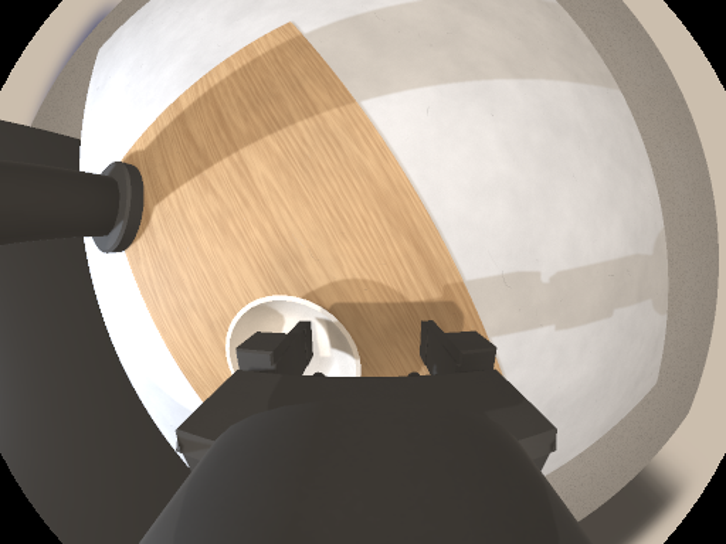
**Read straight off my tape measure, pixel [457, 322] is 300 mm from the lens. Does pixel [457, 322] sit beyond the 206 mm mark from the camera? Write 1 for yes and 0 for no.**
1

